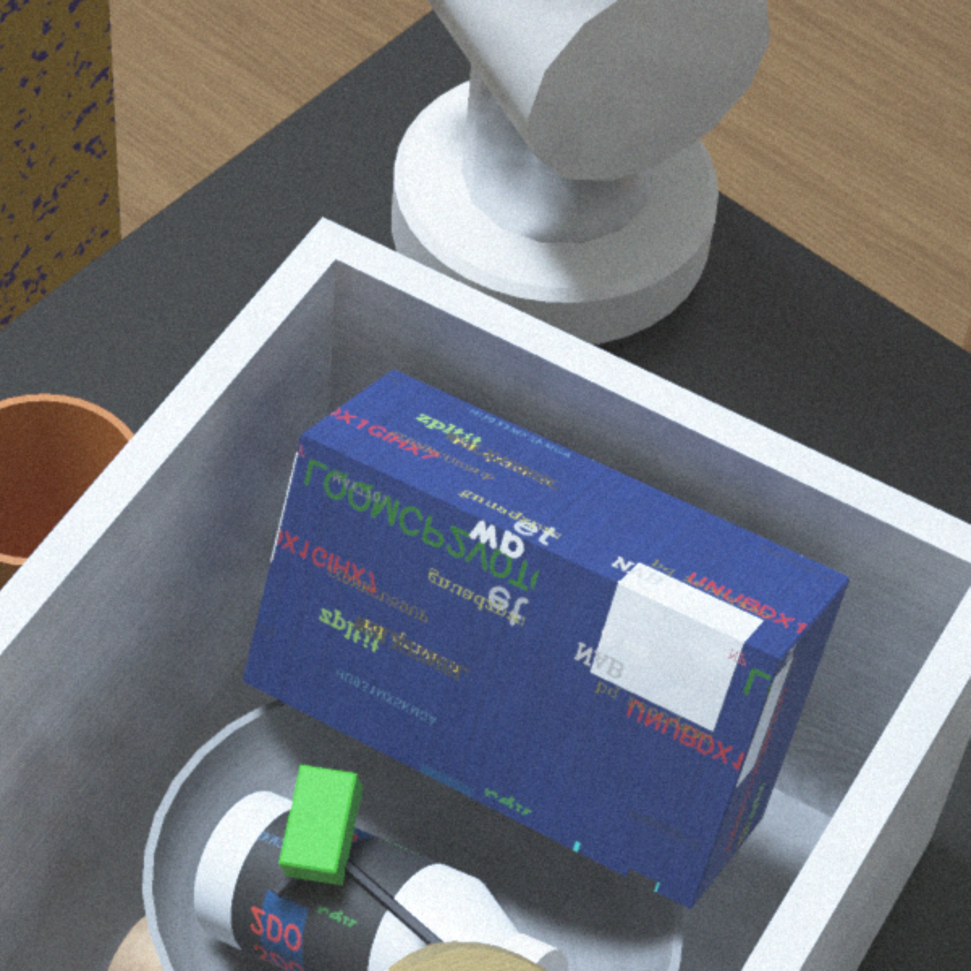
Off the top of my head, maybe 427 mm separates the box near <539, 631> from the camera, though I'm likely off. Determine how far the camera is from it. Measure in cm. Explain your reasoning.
Real size: about 17.7 cm
Edges: (280, 519), (787, 750)
Size in the image = sqrt((787 - 280)^2 + (750 - 519)^2) = 557 px
Focal length: about 2790 px
Depth = focal length * real size / size in the image = 2790 * 17.7 / 557 = 88.7 cm
